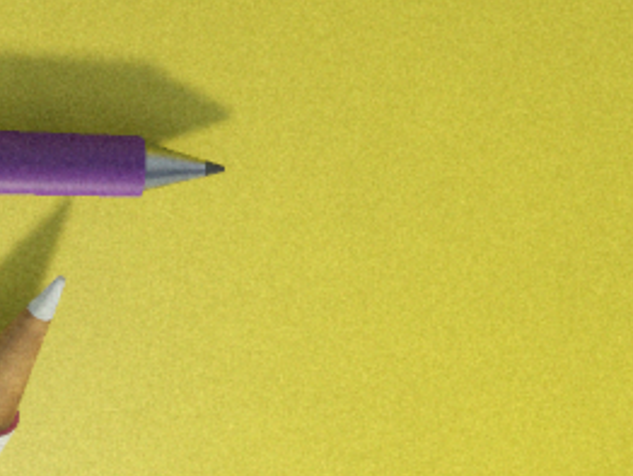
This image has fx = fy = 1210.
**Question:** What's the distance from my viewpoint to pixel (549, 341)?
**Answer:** 30.7 centimeters

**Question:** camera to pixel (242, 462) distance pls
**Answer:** 30.4 centimeters

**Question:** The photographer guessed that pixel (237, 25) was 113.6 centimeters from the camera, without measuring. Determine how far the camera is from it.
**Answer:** 23.4 centimeters

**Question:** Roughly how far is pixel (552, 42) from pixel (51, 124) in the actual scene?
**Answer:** 10.3 centimeters

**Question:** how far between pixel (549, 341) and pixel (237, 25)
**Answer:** 12.4 centimeters

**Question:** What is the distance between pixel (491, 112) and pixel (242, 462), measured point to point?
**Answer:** 10.8 centimeters

